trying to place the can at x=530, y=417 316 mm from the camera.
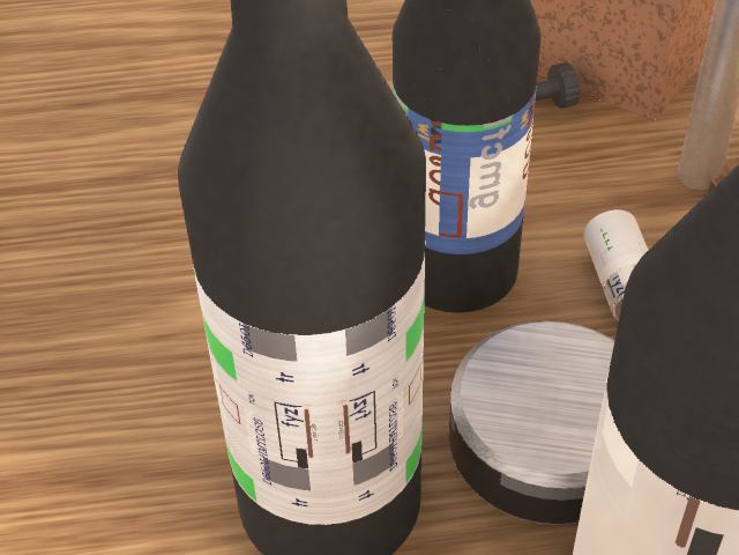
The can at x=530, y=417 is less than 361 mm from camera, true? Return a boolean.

False

